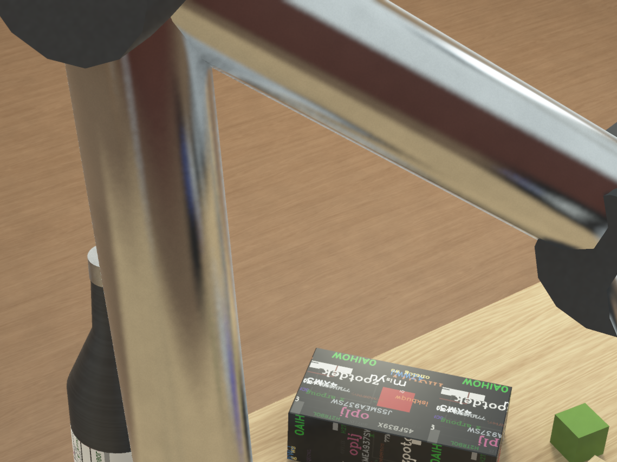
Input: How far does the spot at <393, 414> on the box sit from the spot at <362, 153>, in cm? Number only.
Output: 167.9
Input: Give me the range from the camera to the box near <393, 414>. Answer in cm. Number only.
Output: 111.5
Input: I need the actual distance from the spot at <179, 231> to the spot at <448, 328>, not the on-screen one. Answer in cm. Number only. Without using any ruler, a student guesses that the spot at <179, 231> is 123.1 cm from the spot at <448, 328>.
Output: 68.7
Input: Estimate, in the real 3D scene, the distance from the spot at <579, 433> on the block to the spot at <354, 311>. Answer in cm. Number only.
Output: 118.6
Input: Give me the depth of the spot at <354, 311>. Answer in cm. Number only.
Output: 230.9
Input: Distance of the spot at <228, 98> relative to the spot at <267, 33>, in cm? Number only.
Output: 235
